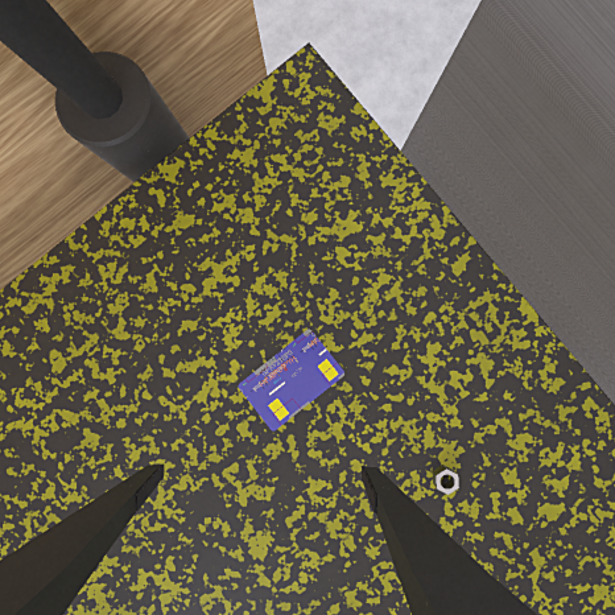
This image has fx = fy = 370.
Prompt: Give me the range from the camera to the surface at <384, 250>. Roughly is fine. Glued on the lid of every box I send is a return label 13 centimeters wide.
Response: about 34 centimeters

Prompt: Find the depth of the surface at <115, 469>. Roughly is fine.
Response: about 34 centimeters

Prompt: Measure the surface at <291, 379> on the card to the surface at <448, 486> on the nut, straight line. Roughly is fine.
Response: about 17 centimeters

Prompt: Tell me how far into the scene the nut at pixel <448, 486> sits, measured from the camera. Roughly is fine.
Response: about 33 centimeters

